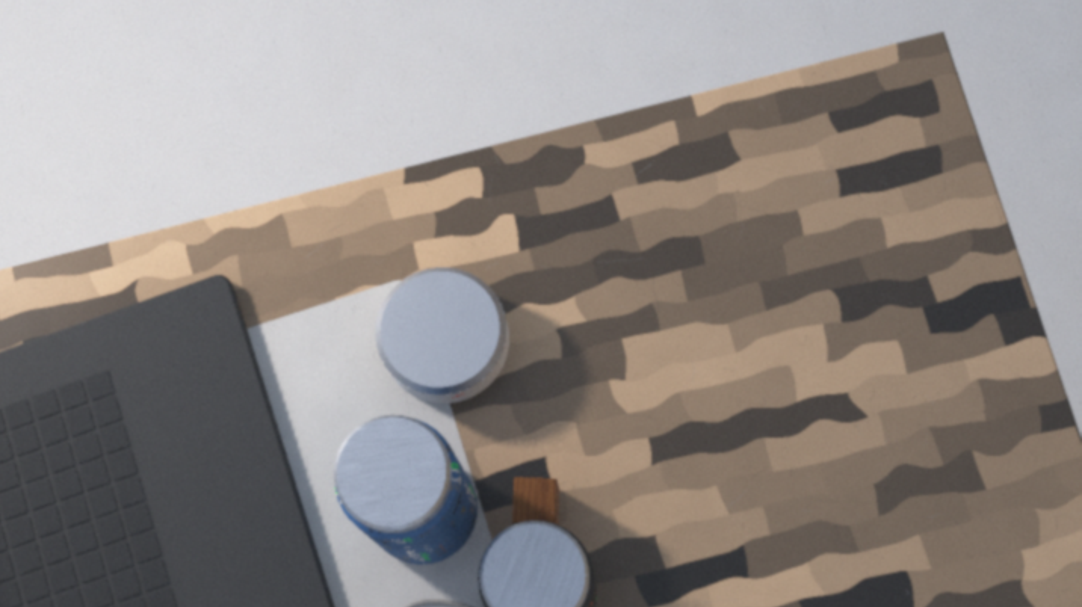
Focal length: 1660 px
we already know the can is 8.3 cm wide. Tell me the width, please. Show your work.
Actual size ≈ 8.3 cm (from the question)
No estimate is needed, so the answer is 8.3 cm.
